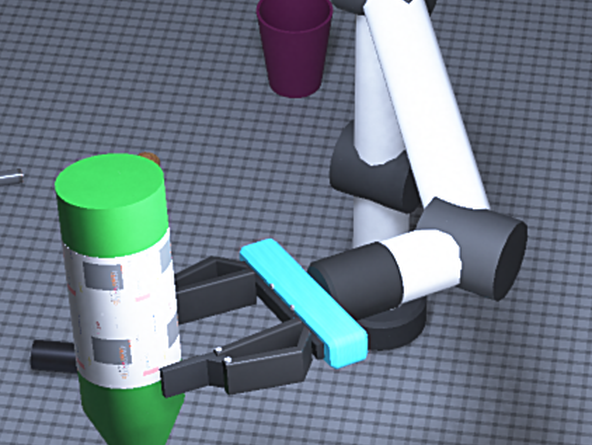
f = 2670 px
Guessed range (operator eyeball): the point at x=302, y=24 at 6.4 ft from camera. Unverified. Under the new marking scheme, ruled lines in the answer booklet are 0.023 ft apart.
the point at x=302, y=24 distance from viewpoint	8.7 ft
